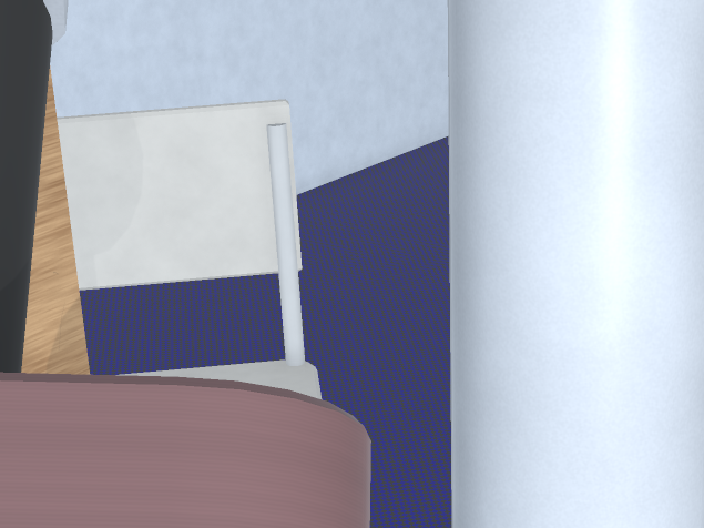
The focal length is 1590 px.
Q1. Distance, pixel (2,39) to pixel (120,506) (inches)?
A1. 2.7 inches.

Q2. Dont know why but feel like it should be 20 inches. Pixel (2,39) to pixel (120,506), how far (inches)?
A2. 2.7 inches.

